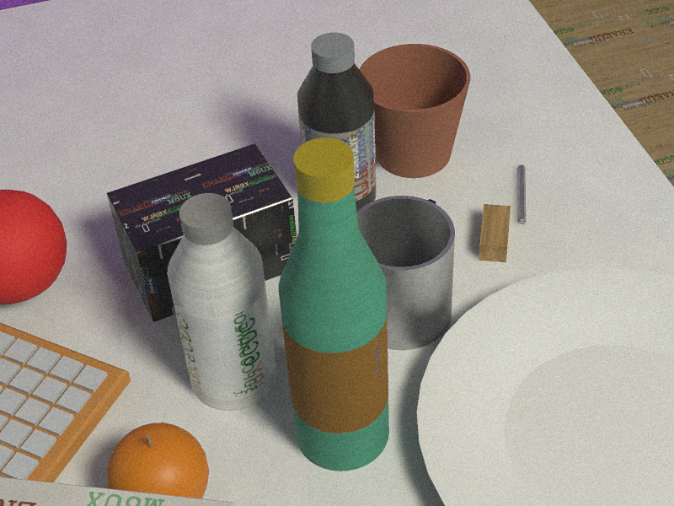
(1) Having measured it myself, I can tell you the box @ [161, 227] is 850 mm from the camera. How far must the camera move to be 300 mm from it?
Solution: 550 mm
